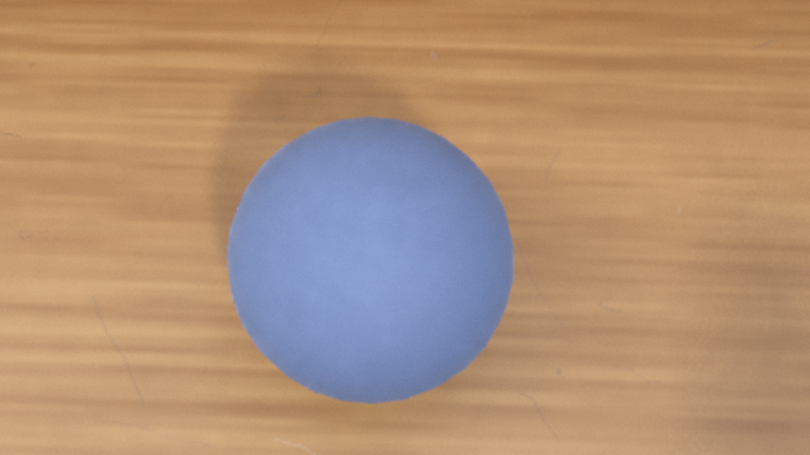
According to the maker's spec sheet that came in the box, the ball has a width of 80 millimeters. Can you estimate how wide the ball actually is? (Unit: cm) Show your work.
Physical size ≈ 8.0 cm (as stated)
So the width is 8.0 cm.
